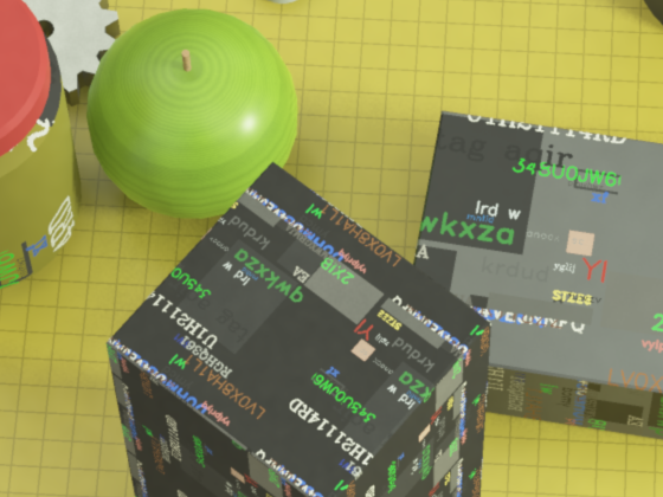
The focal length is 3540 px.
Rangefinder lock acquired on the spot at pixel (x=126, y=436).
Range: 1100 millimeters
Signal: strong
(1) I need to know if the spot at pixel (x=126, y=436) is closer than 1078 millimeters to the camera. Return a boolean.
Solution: False
